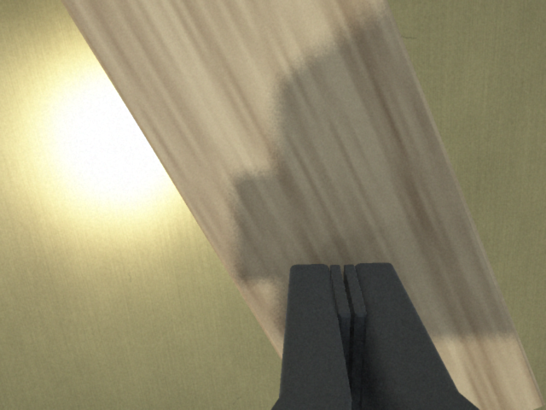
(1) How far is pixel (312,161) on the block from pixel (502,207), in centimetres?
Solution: 9.3 centimeters
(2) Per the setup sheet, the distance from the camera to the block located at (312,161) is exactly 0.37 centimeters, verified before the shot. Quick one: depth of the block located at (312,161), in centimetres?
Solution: I think there's been a mix-up: it looks like 8.8 centimeters, not 0.37 centimeters.
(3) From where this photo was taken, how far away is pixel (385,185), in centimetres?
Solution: 9 centimeters
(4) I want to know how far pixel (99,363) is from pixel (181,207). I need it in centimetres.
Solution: 6.5 centimeters
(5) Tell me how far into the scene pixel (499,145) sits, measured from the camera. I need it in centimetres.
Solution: 14.9 centimeters
